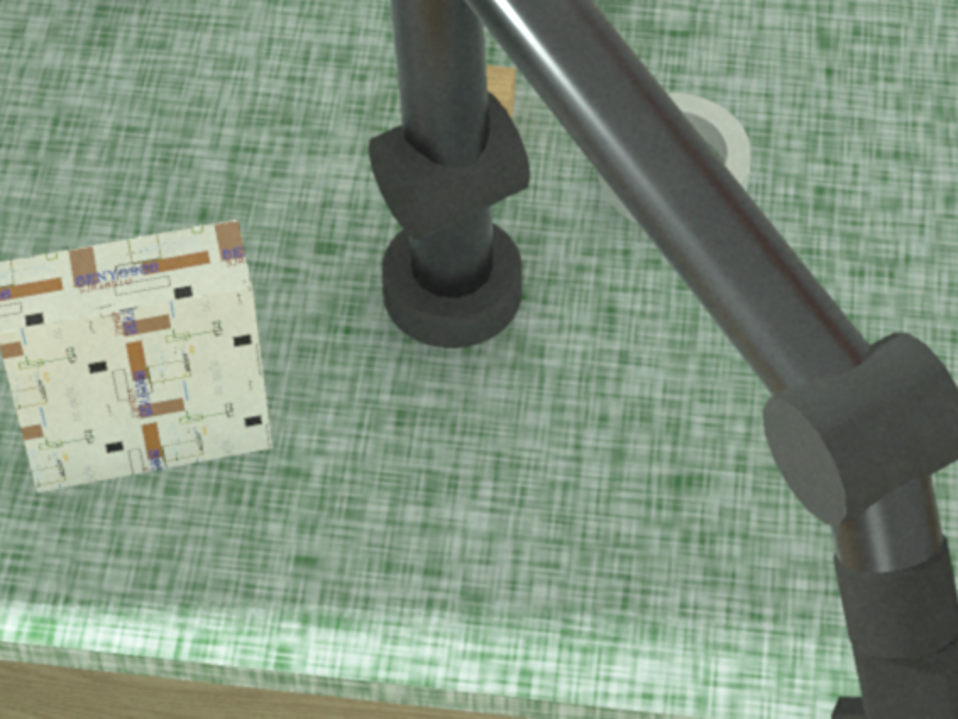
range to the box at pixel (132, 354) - 1.66 meters
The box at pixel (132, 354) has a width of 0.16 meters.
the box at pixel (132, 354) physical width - 0.16 meters
